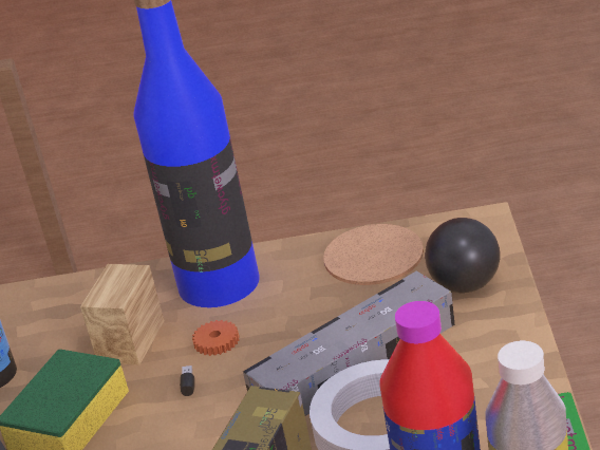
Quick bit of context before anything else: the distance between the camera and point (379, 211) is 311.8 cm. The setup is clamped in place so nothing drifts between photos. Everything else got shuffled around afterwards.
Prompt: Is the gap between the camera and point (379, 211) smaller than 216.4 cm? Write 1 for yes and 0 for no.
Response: 0

